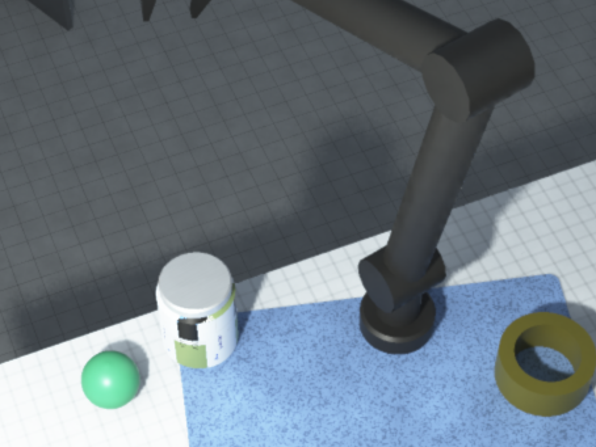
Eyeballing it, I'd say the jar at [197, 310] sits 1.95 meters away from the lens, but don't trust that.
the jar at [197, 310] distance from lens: 1.6 meters
